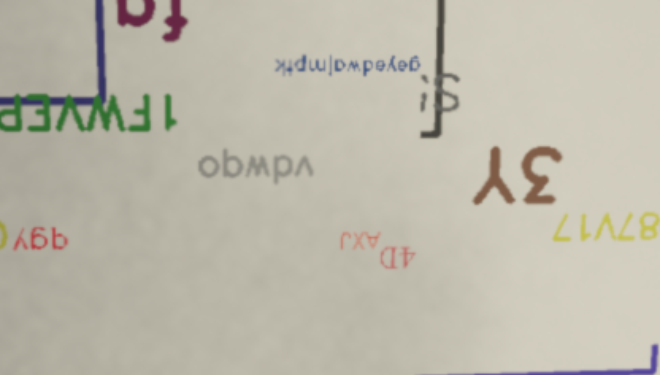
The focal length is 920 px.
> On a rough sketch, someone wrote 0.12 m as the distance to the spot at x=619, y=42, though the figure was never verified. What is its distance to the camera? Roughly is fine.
approximately 0.16 m
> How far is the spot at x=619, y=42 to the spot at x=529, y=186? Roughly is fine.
approximately 0.03 m
